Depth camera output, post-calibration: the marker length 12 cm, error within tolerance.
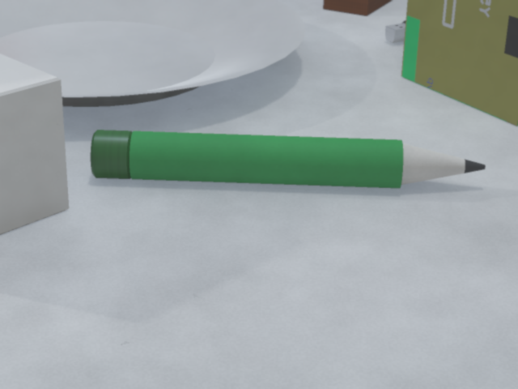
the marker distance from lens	32 cm
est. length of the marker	12 cm
